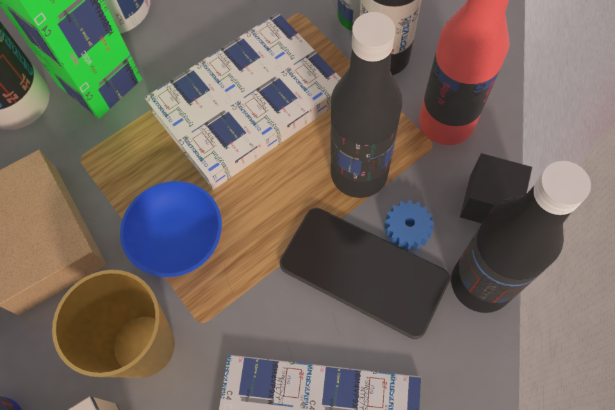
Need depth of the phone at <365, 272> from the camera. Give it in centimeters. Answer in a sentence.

Measured from the camera, the phone at <365, 272> is 60 cm away.

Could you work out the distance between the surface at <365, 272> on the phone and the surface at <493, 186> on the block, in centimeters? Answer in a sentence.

In the real scene, the surface at <365, 272> on the phone and the surface at <493, 186> on the block are separated by 14.6 cm, point to point.

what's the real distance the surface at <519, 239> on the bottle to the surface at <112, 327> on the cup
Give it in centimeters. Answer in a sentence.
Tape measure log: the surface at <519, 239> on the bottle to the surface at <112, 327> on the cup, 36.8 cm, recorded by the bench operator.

Measured in 3D, the distance from the surface at <519, 239> on the bottle to the surface at <112, 327> on the cup is 36.8 cm.

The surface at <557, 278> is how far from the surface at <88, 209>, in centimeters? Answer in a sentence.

In the real scene, the surface at <88, 209> and the surface at <557, 278> are separated by 88.5 cm, point to point.

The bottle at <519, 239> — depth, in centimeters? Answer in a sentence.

The range from the camera to the bottle at <519, 239> is 44.3 cm.

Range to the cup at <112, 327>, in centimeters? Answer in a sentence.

The scene depth at the cup at <112, 327> is 57.7 cm.

